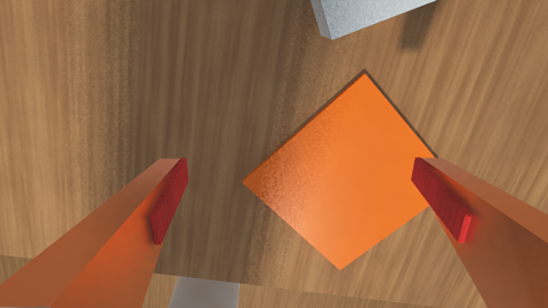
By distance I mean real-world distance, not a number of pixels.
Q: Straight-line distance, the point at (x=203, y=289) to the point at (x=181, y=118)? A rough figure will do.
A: Around 13 inches
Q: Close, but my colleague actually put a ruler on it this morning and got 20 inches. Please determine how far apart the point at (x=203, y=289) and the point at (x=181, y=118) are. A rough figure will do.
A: 20 inches
